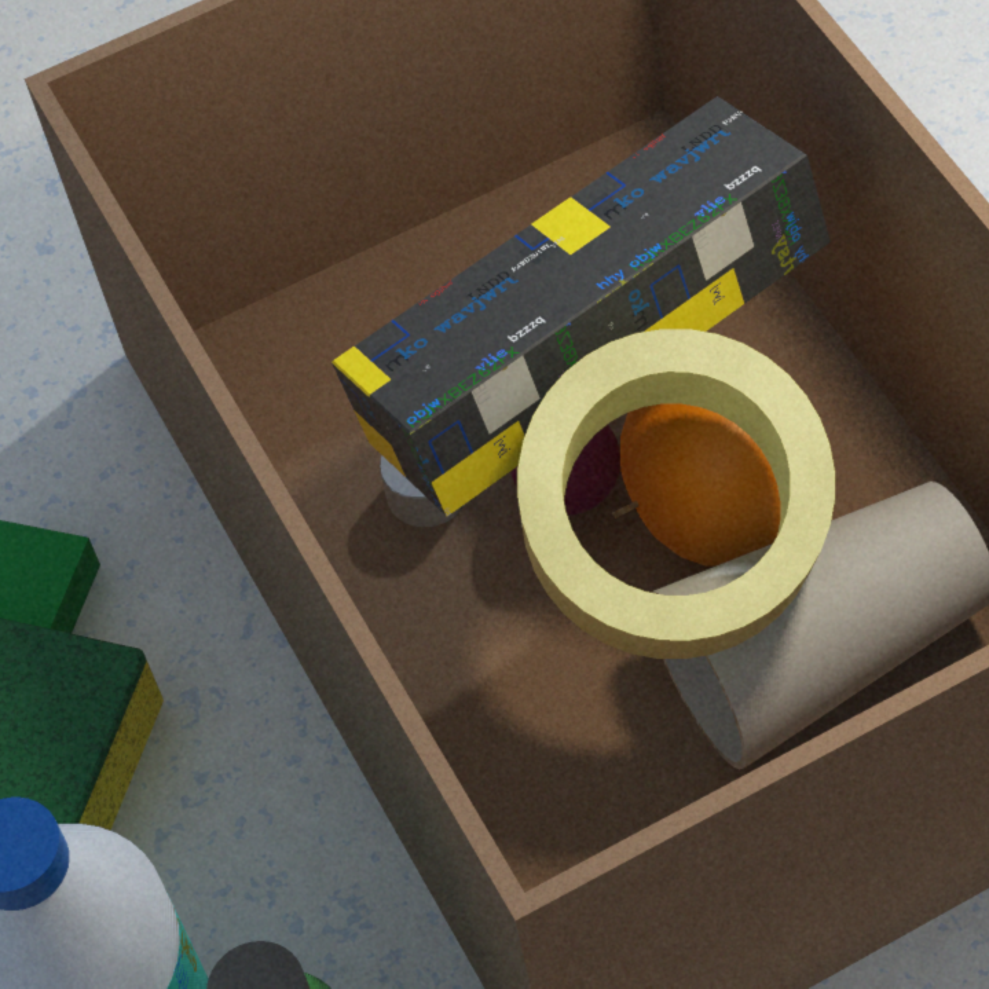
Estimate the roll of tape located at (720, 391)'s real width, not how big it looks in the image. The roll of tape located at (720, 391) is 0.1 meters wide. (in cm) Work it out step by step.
True span ≈ 10.0 cm (your figure)
Answer: 10.0 cm
